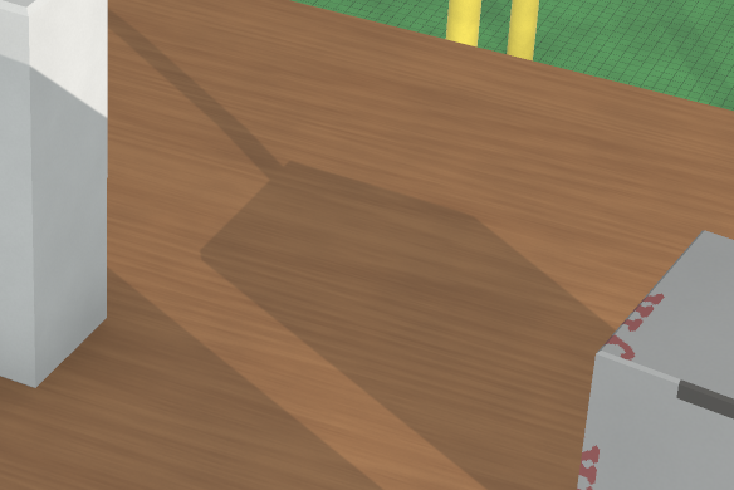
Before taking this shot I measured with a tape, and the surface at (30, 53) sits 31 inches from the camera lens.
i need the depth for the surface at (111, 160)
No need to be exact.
39 inches
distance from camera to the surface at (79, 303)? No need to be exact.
34 inches
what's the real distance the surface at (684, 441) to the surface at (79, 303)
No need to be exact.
15 inches
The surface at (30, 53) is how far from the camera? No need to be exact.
31 inches
